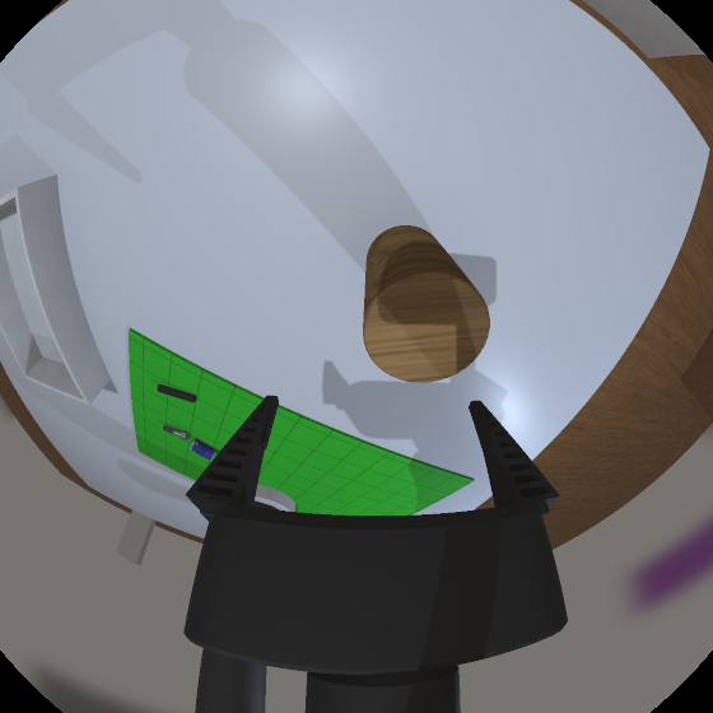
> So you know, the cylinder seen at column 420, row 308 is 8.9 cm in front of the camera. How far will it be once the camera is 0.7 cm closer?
That would be 8.2 cm.
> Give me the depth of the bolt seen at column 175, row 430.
It's 25.8 cm away.
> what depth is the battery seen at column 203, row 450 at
It's 26.4 cm away.
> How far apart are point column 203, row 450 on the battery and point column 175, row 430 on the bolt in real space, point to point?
It comes to 3.7 cm.
